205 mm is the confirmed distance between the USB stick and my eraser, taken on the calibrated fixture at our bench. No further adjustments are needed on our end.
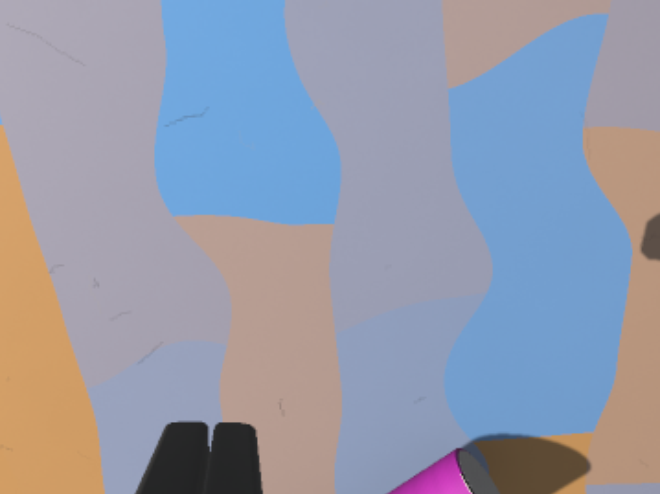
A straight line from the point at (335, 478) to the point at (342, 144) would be 82 mm long.
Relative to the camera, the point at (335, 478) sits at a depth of 199 mm.
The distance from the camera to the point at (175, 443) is 107 mm.
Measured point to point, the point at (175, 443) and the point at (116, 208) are 69 mm apart.
